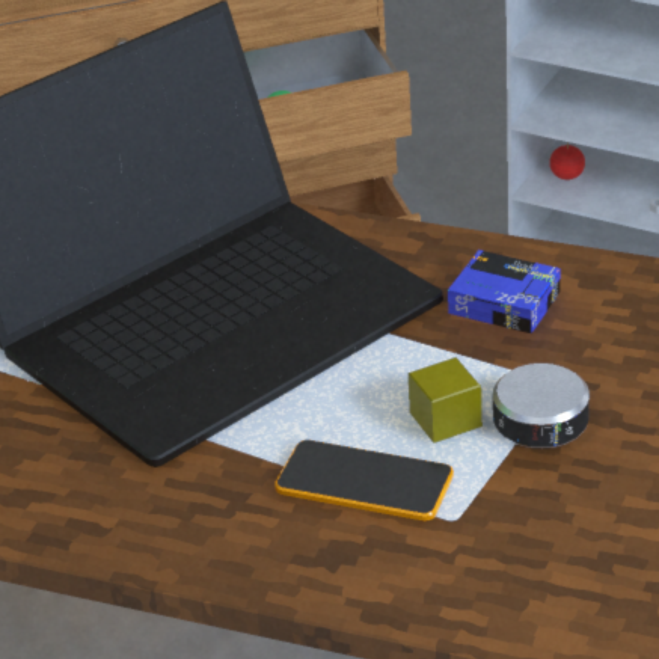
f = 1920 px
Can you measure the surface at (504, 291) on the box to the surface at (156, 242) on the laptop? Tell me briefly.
~0.35 metres
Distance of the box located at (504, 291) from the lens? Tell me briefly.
The camera is 1.82 metres from the box located at (504, 291).
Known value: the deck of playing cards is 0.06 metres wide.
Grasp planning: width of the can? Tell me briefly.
It measures about 0.08 metres.
